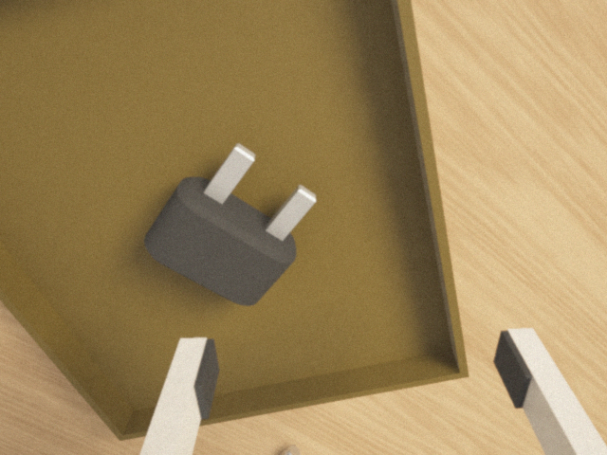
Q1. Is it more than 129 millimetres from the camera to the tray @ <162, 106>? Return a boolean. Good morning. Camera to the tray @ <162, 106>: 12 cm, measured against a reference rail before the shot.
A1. false

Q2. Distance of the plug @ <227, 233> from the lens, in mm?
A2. The camera is 119 millimetres from the plug @ <227, 233>.

